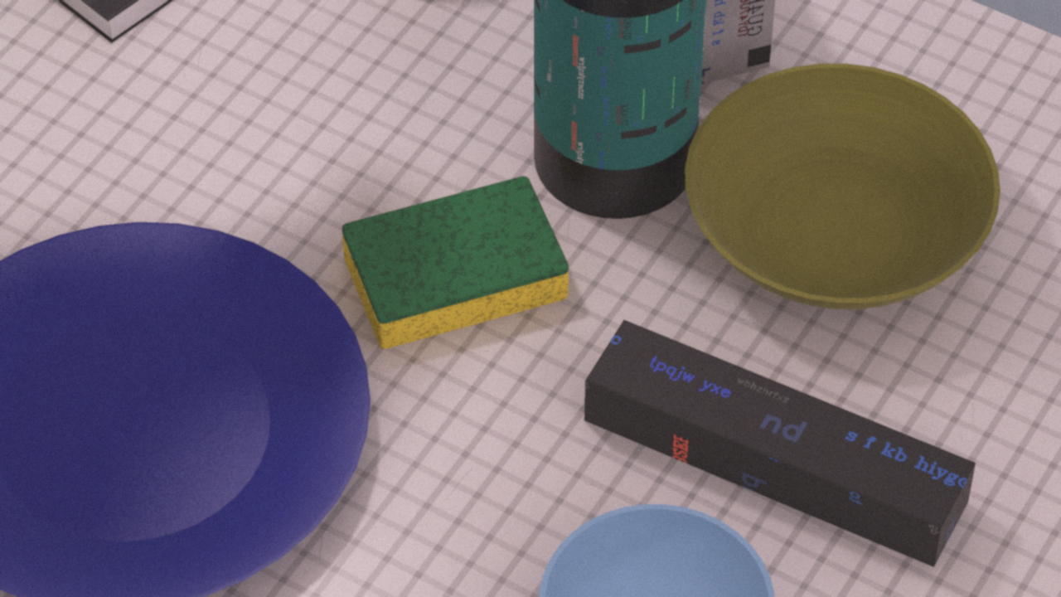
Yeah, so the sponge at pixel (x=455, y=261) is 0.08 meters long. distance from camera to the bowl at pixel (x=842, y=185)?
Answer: The range from the camera to the bowl at pixel (x=842, y=185) is 1.26 meters.
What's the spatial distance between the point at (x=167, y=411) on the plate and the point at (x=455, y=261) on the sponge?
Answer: The 3D distance between the point at (x=167, y=411) on the plate and the point at (x=455, y=261) on the sponge comes to 0.13 meters.
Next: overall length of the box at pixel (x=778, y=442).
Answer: The true length of the box at pixel (x=778, y=442), not its pixel size, is 0.15 meters.
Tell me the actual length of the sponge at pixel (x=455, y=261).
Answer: Along its longest axis, the sponge at pixel (x=455, y=261) measures 0.08 meters.
